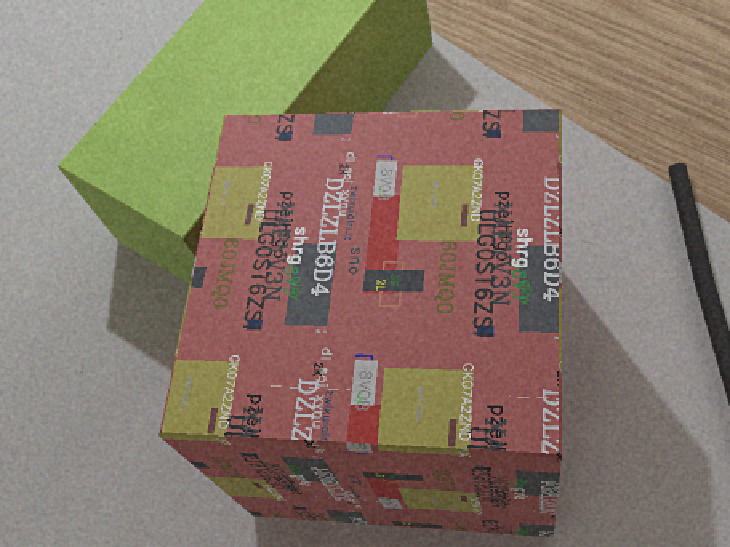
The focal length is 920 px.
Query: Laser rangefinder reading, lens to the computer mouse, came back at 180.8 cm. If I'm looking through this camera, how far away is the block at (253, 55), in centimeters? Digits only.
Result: 33.4
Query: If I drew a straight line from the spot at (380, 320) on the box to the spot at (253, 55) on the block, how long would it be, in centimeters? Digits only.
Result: 14
